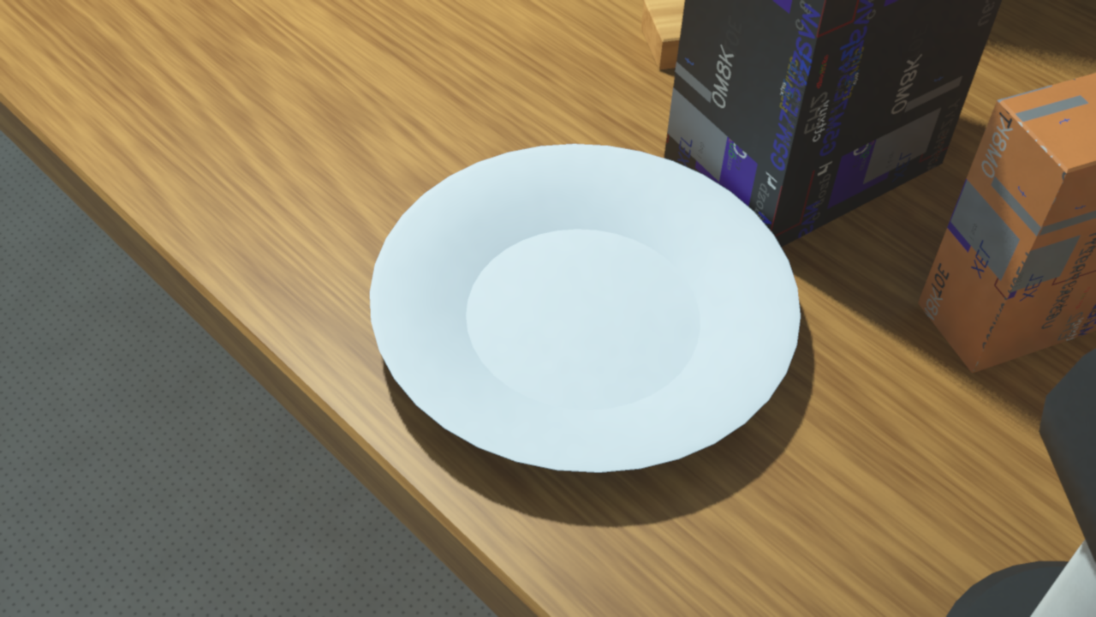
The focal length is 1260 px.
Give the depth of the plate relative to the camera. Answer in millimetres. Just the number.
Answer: 444
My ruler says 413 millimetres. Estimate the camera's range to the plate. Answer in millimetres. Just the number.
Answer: 413
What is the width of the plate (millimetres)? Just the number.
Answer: 136
